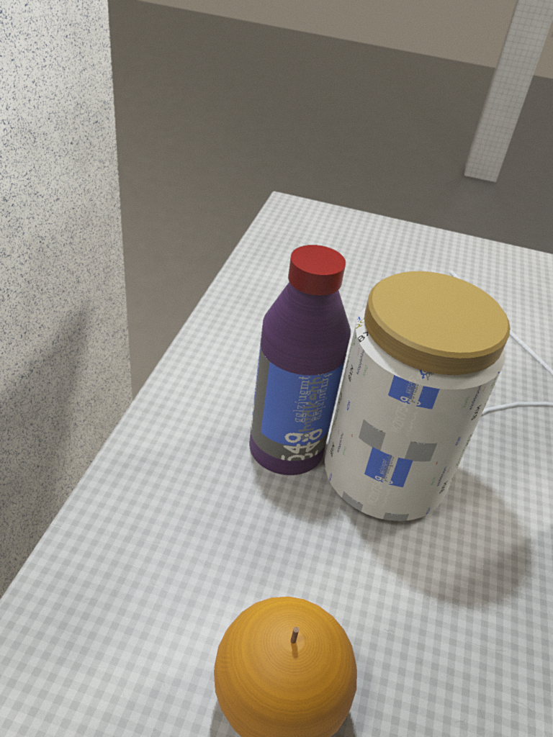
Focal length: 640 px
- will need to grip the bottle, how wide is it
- about 5cm
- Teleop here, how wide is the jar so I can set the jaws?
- about 7.9cm
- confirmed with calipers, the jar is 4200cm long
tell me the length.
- 4200cm can't be right. It looks like about 15.2cm.
